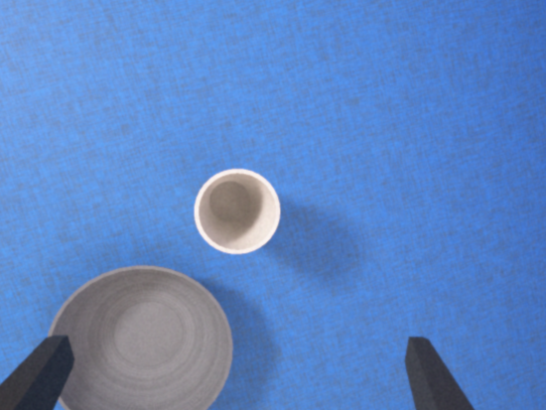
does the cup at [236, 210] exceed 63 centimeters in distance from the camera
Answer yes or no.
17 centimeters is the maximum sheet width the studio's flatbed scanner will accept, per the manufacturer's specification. no
